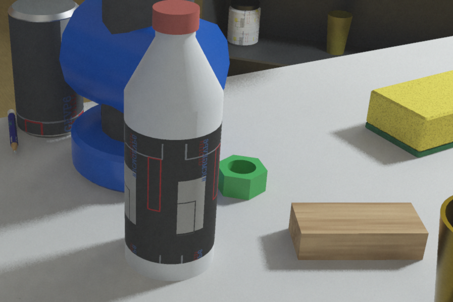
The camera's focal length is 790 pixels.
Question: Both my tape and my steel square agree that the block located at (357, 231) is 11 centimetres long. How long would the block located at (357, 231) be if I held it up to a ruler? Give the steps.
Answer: Physical span ≈ 11.0 cm (from the question)
So the length is 11.0 cm.
